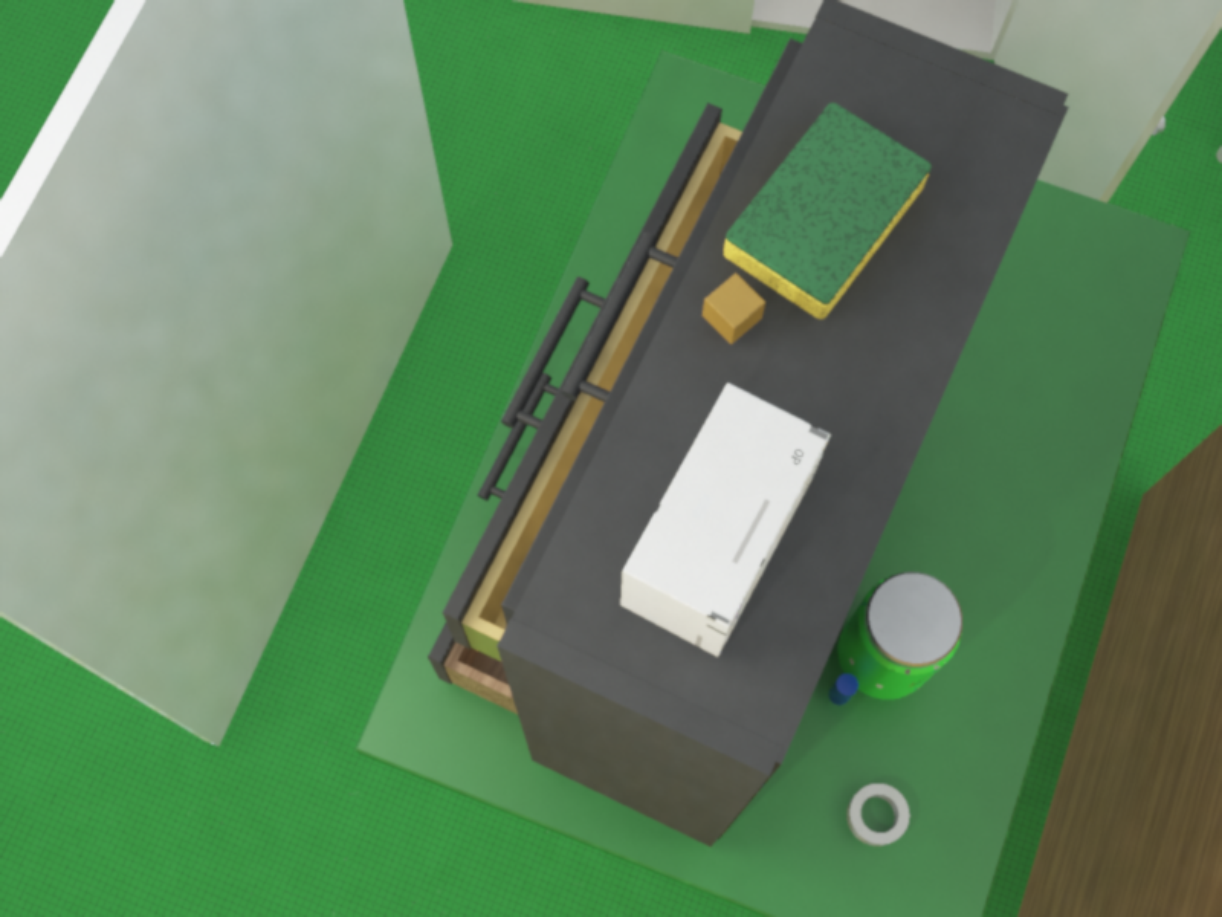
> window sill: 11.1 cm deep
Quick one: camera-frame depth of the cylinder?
132.6 cm
